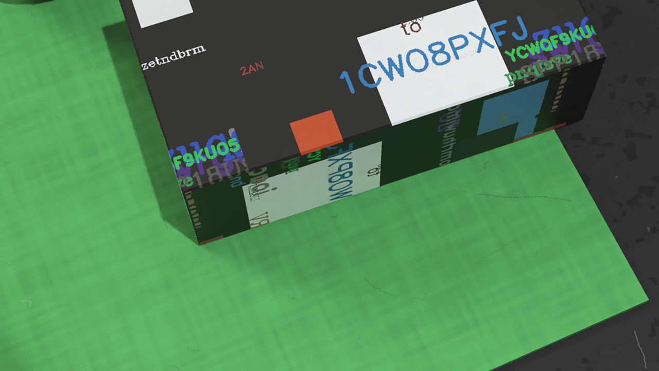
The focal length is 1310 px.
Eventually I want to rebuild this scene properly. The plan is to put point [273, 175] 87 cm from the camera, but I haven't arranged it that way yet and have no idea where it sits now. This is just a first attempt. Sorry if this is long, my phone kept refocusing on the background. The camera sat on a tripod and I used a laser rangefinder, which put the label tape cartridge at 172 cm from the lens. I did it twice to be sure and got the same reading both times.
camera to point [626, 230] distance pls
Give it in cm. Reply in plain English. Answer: Relative to the camera, point [626, 230] sits at a depth of 52.7 cm.
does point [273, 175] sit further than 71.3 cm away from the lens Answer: no
